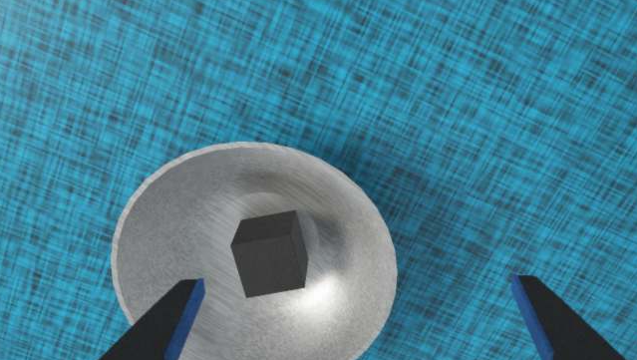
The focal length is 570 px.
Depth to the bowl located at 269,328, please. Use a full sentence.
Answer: The camera is separated from the bowl located at 269,328 by 37 cm.
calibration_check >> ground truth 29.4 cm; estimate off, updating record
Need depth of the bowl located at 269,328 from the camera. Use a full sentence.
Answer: Seen from the camera, the bowl located at 269,328 lies at a depth of 29.4 cm.
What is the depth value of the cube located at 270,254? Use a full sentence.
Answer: In camera coordinates, the cube located at 270,254 has a depth of 25.8 cm.
